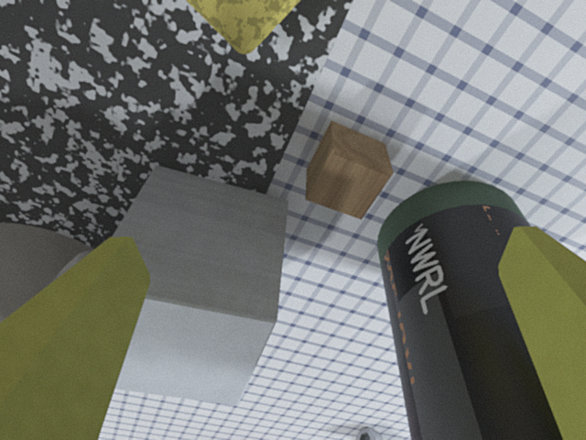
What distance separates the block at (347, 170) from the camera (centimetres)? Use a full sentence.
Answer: The z-distance from the camera to the block at (347, 170) is 11.4 cm.
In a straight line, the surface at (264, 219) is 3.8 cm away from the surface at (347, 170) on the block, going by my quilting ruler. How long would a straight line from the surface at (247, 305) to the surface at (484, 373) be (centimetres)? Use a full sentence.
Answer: The straight-line distance between the surface at (247, 305) and the surface at (484, 373) is 6.5 cm.
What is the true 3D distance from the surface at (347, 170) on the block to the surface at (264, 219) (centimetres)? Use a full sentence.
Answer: The Euclidean distance from the surface at (347, 170) on the block to the surface at (264, 219) measures 3.8 cm.
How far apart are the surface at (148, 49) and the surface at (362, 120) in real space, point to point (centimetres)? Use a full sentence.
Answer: Measured point to point, the surface at (148, 49) and the surface at (362, 120) are 7.1 cm apart.
